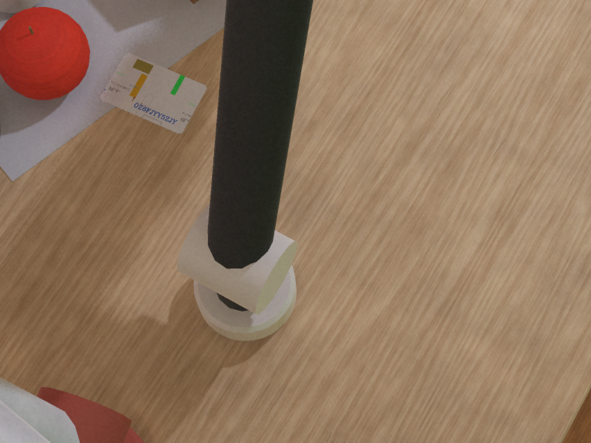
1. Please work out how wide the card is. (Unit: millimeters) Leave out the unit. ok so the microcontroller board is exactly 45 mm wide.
53
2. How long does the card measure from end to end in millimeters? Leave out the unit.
84
